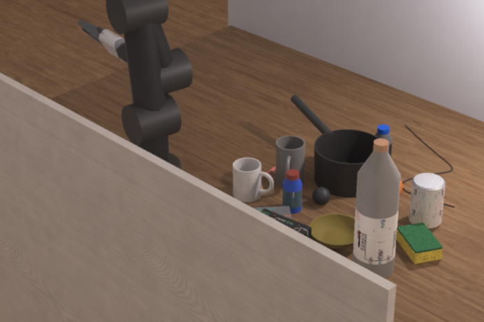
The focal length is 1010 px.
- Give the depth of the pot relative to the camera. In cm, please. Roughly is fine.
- 255 cm
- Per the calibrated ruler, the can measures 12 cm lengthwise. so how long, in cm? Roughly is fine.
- 12 cm
